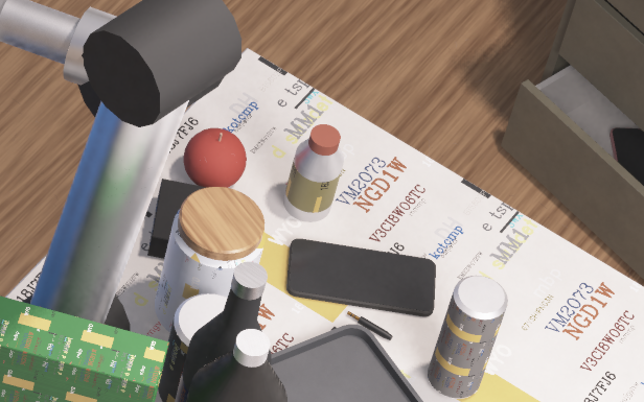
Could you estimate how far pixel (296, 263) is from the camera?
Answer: About 3.92 m
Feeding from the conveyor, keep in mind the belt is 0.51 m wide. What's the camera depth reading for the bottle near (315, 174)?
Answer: About 3.92 m
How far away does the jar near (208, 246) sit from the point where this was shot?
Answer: About 3.74 m
